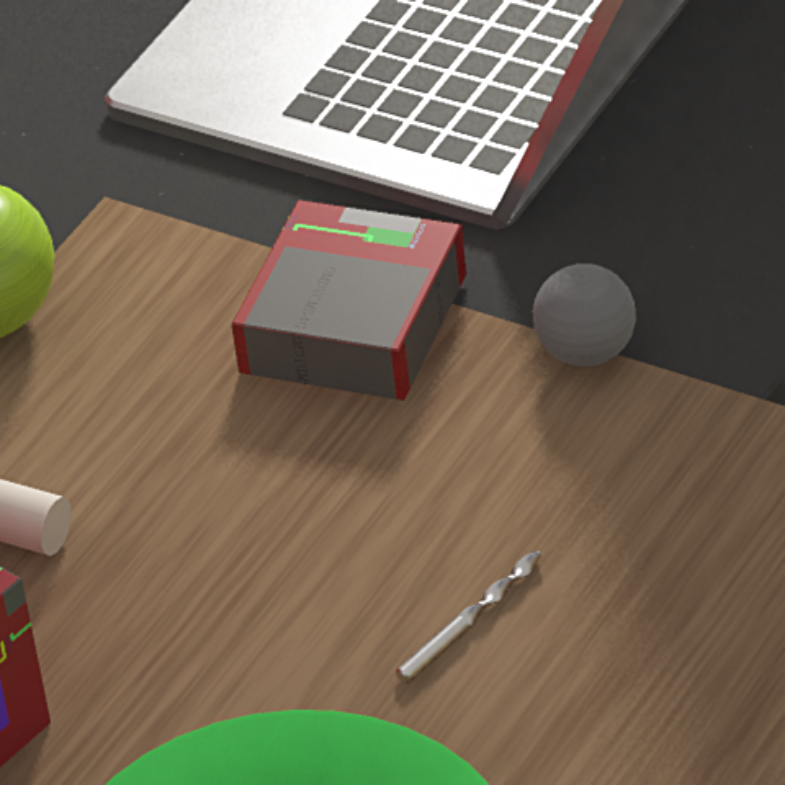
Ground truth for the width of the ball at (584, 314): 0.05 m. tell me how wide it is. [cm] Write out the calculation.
Actual size = 5.0 cm (from the question)
Answer: 5.0 cm
